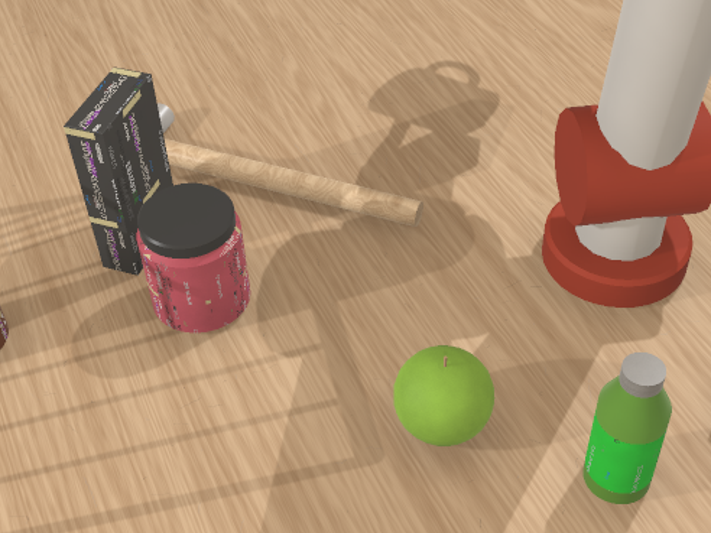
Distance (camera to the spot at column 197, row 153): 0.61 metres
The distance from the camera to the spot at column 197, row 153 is 0.61 metres.
